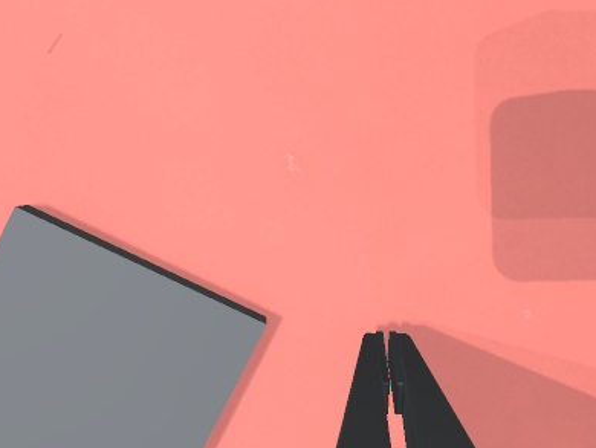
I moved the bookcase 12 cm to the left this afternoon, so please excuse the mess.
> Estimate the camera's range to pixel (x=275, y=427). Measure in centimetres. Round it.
about 11 cm
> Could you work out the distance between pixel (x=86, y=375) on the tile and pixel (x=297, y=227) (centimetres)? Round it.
about 4 cm
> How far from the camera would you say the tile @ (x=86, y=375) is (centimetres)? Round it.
about 10 cm
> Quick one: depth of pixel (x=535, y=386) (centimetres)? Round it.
about 11 cm
